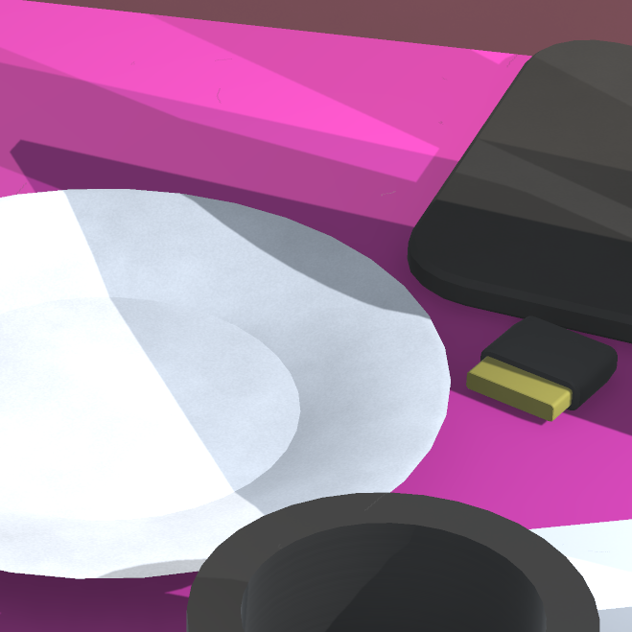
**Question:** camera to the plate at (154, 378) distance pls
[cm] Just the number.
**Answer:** 100.8

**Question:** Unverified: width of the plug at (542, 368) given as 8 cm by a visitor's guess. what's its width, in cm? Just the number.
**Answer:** 3.5

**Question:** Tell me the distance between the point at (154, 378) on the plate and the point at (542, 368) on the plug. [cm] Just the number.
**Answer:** 11.5

